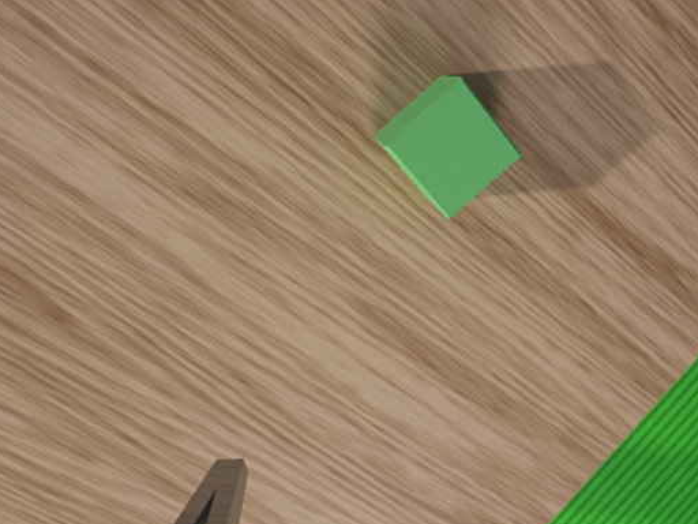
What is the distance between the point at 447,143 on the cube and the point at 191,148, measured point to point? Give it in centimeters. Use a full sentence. From the point at 447,143 on the cube to the point at 191,148 it is 9.6 cm.
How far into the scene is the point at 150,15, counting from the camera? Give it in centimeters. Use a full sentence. The range from the camera to the point at 150,15 is 24.2 cm.
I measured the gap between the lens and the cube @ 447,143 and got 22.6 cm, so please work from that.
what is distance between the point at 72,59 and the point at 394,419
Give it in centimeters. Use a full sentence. The 3D distance between the point at 72,59 and the point at 394,419 comes to 18.7 cm.
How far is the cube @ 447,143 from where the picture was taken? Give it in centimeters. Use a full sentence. The z-distance from the camera to the cube @ 447,143 is 22.6 cm.
